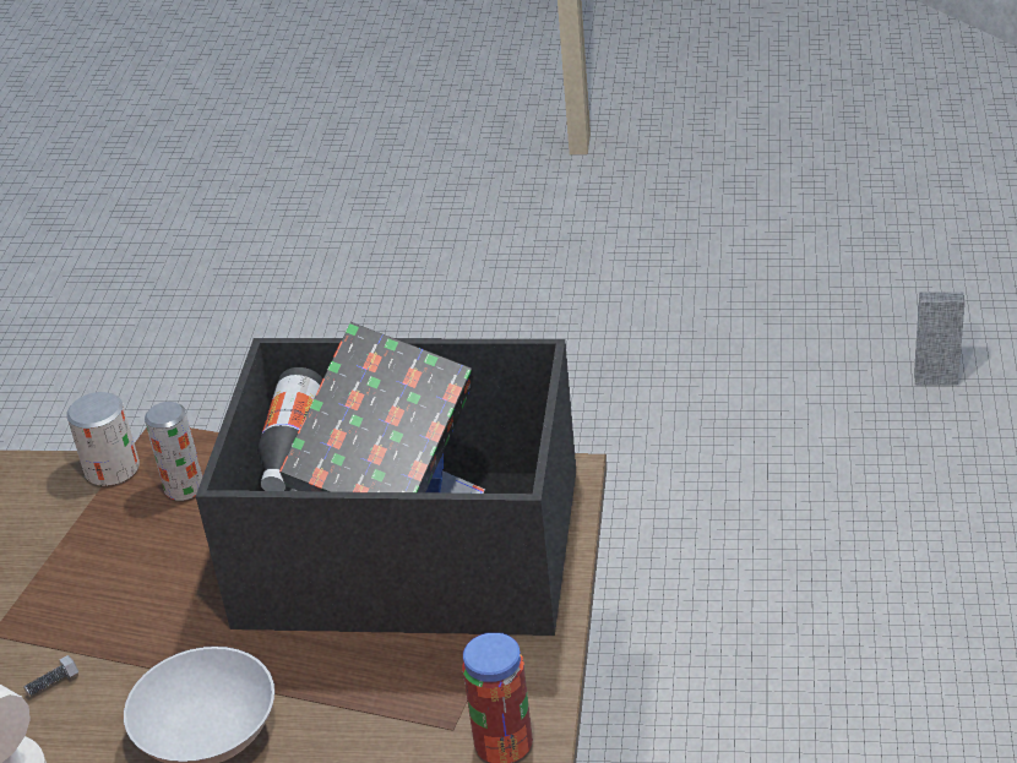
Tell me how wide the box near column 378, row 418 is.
17 cm
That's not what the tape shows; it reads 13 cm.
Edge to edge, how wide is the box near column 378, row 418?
13 cm
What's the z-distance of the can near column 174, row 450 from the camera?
187 cm
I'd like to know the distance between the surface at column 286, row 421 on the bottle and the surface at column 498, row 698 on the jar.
38 cm
